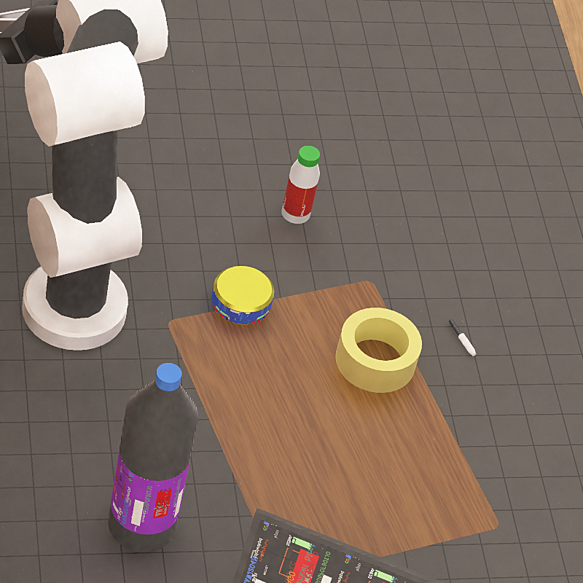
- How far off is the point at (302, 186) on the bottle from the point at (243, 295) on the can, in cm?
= 20
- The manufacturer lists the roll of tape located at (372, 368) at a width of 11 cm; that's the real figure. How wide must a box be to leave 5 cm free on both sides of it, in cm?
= 21
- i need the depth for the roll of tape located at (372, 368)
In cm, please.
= 298
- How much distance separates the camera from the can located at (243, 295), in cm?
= 305
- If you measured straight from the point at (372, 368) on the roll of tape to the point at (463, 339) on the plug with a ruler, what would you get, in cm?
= 18
